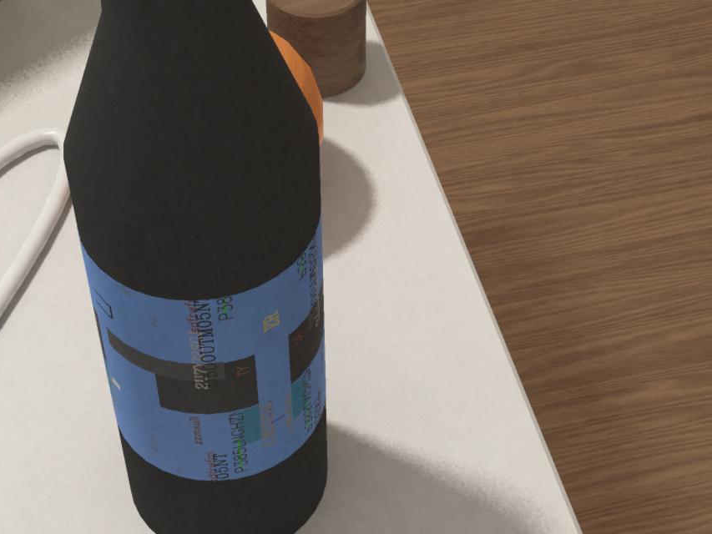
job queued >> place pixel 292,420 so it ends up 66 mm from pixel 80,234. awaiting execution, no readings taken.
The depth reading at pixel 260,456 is 401 mm.
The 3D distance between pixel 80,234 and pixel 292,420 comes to 81 mm.
